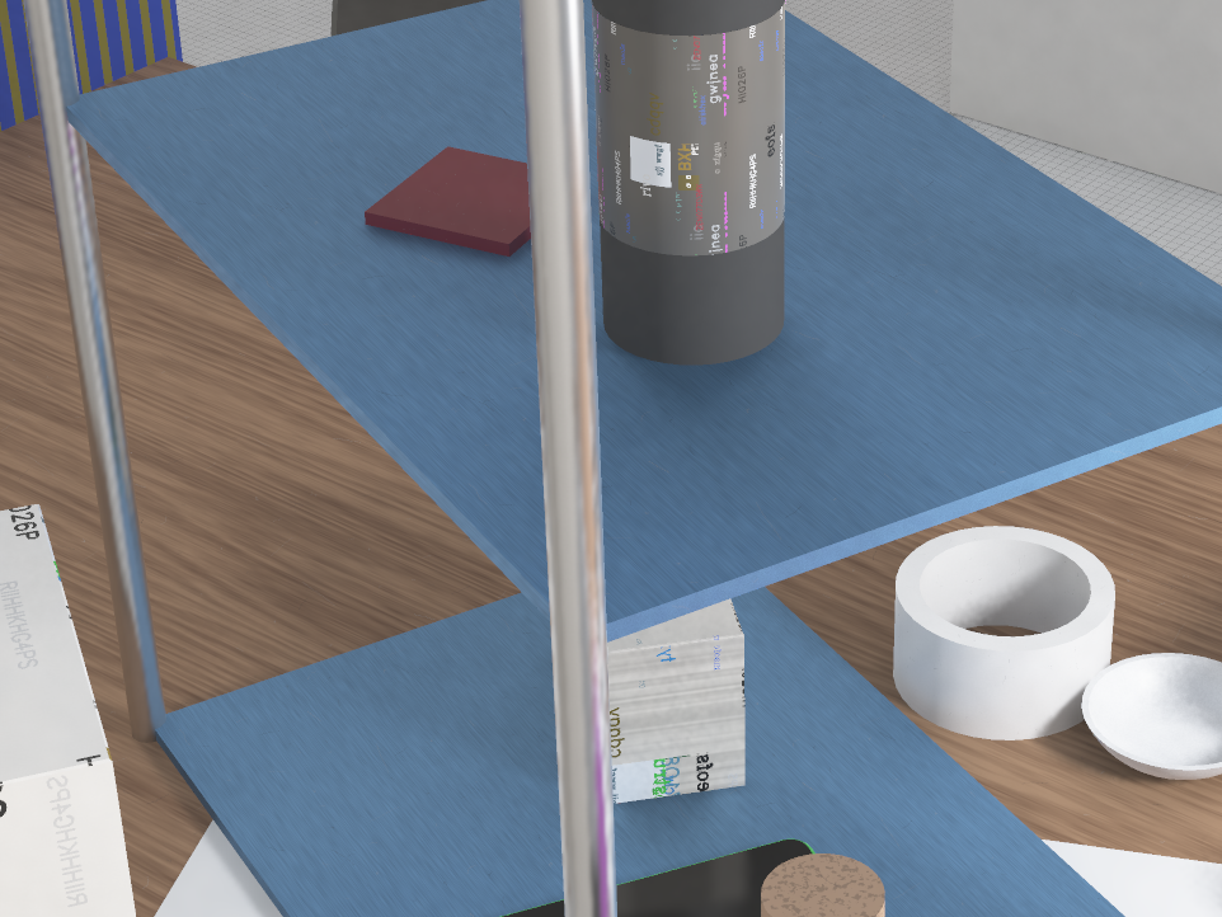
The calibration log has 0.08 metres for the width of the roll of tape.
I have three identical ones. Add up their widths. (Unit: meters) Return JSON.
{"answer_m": 0.24}
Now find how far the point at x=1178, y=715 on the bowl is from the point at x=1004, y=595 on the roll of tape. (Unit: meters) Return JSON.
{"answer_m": 0.09}
